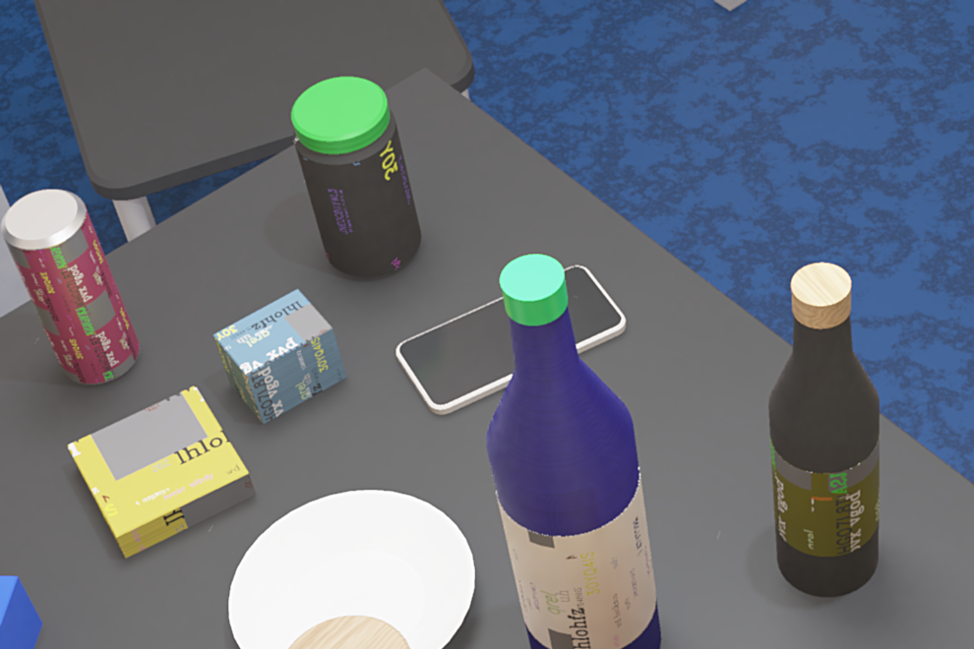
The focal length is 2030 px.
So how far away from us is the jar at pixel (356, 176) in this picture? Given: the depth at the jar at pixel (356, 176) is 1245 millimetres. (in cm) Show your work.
Distance from the camera = 124.5 cm (as stated)
No estimate is needed, so the answer is 124.5 cm.
